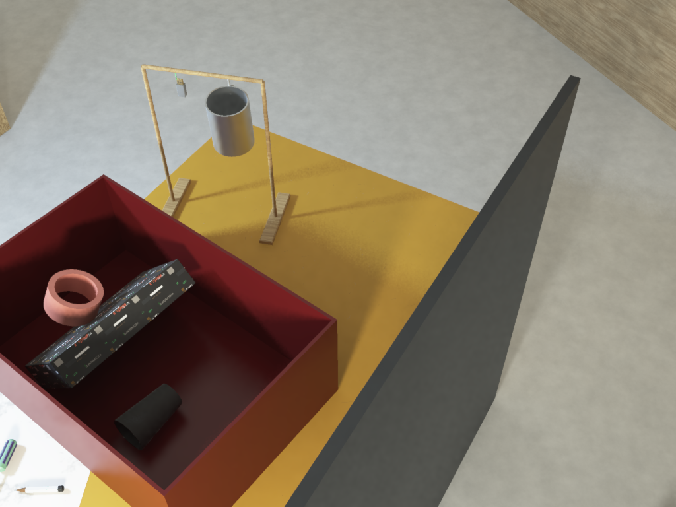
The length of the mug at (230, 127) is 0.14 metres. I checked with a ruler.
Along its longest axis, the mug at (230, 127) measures 0.14 metres.
